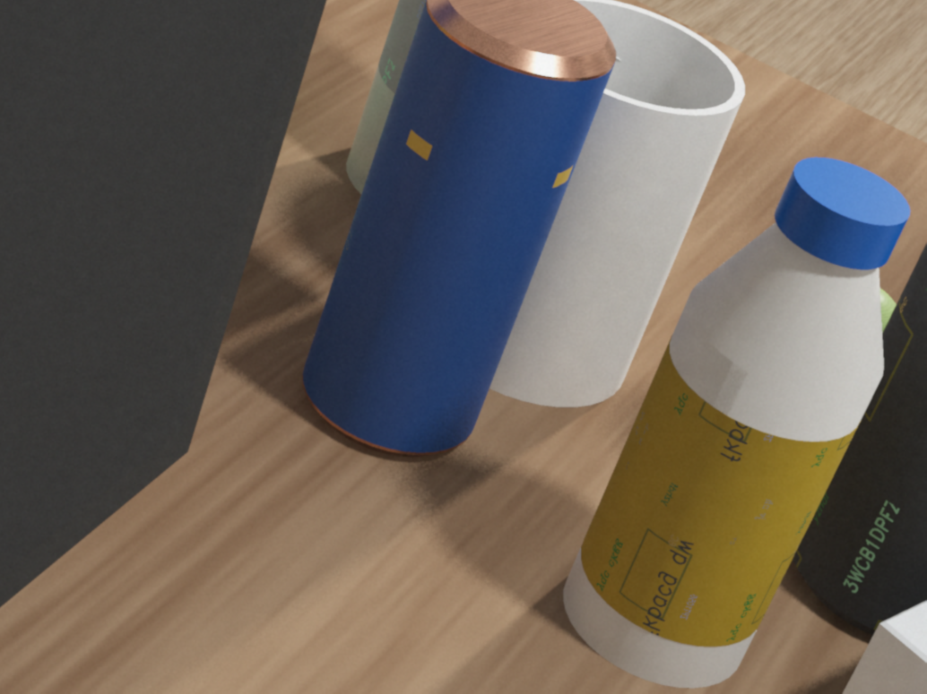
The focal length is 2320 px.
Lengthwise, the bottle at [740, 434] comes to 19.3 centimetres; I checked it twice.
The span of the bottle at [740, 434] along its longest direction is 19.3 centimetres.
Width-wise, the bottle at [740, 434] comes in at 6.7 centimetres.
